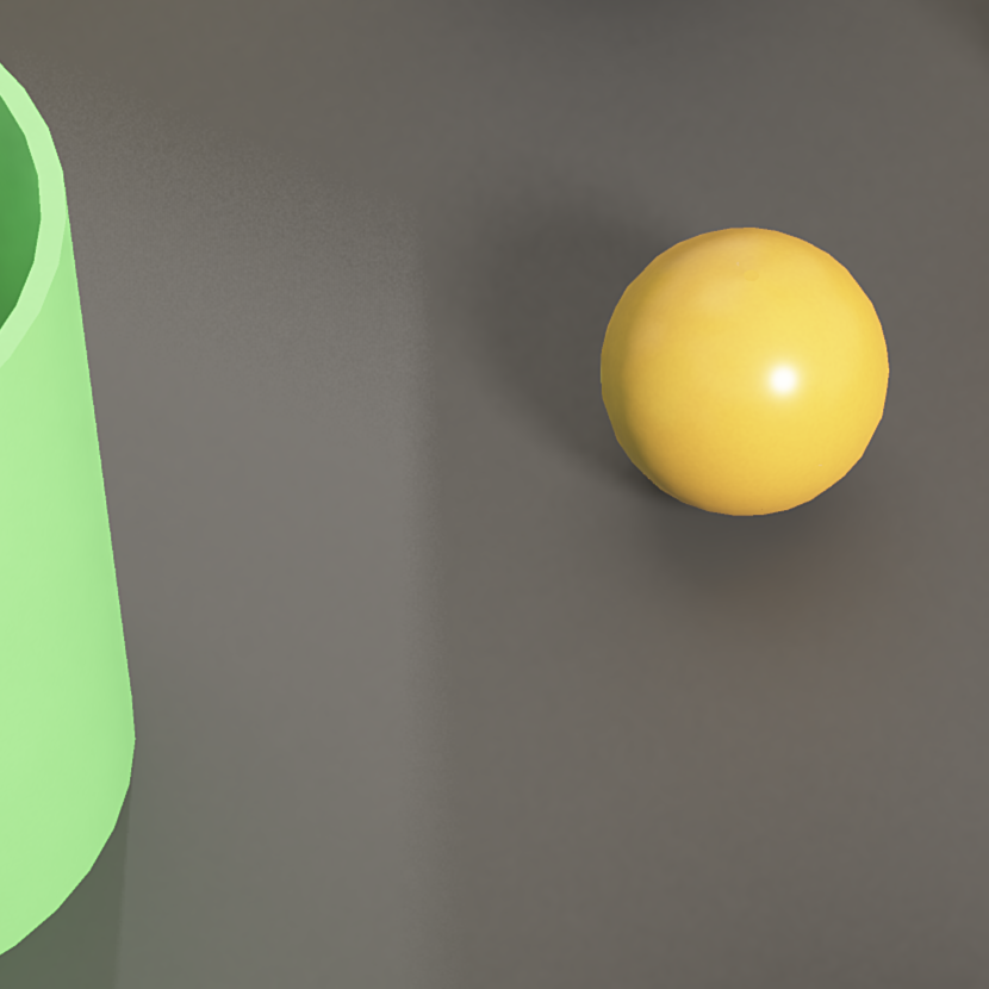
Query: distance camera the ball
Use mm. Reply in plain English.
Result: The camera is separated from the ball by 550 millimeters.
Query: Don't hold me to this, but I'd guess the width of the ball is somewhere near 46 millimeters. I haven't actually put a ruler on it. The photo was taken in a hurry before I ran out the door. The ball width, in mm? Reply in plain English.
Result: For the ball, the width is 42 millimeters.
